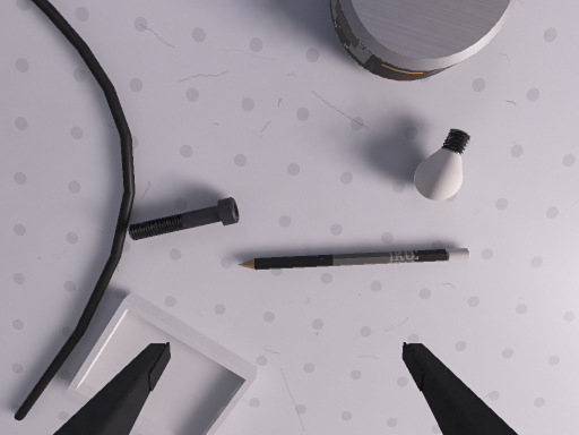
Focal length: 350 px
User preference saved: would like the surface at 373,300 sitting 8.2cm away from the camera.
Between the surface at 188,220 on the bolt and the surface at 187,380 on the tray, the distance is 11cm.
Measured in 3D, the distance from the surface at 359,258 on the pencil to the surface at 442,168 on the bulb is 6.9cm.
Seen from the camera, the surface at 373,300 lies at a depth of 22.2cm.
